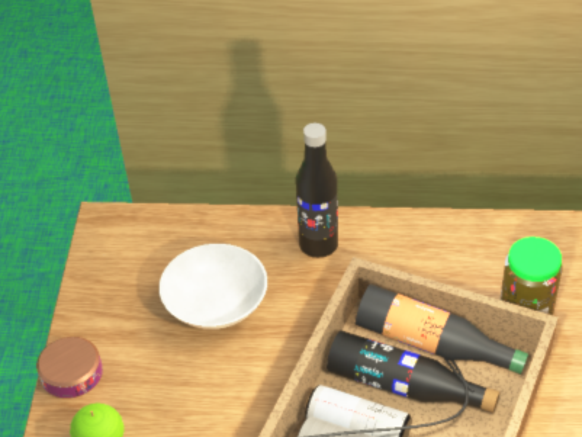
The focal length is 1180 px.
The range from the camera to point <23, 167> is 3.2 m.
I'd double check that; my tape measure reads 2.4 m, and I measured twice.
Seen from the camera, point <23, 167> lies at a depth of 2.4 m.
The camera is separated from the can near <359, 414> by 1.1 m.
